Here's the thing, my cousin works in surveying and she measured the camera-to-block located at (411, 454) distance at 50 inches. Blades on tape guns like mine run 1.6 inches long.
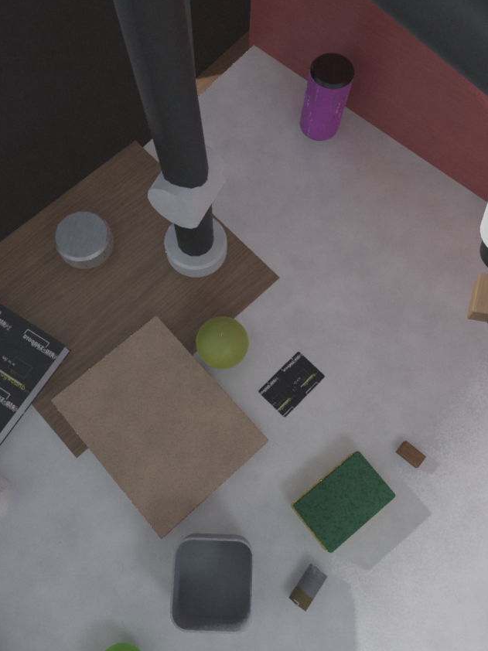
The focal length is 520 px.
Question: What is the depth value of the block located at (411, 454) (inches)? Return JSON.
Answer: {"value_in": 50}

